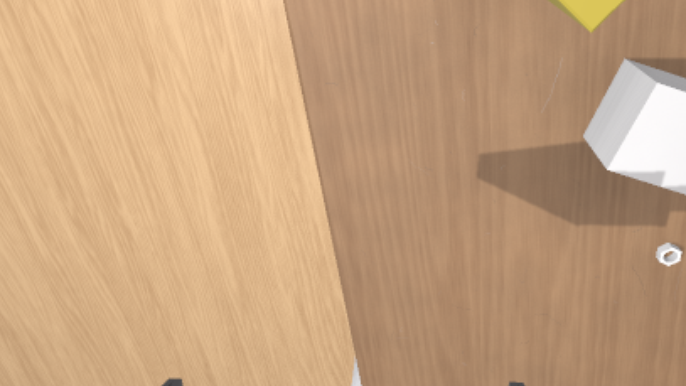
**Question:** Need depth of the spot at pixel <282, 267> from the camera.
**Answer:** Around 121.9 centimeters.

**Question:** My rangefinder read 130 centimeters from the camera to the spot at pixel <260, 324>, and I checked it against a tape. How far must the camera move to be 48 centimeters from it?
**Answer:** That would be 82 centimeters.

